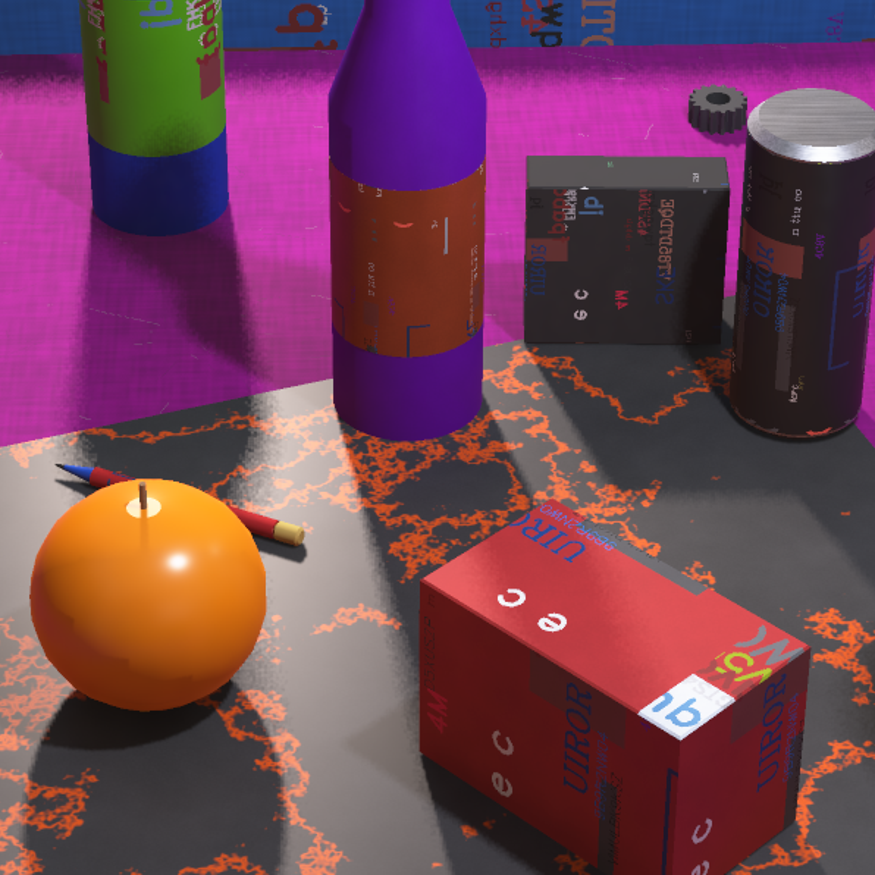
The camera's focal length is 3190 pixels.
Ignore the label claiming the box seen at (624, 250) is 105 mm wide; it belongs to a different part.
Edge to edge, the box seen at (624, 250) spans 82 mm.
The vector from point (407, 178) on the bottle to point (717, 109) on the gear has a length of 307 mm.
